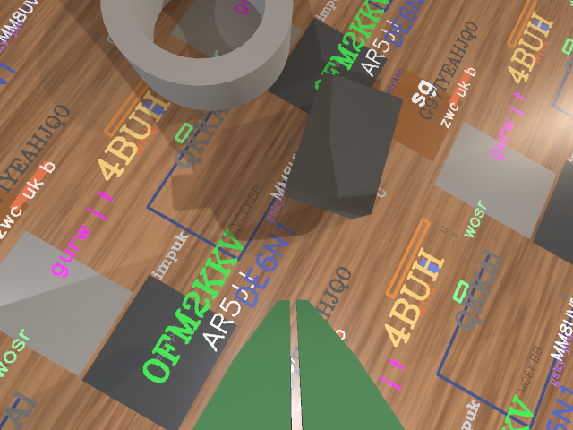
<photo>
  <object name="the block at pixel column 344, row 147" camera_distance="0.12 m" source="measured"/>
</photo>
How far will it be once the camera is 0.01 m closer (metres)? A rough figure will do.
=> 0.11 m
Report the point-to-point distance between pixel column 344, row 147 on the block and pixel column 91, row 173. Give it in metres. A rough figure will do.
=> 0.15 m
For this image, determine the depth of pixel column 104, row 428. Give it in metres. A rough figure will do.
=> 0.12 m
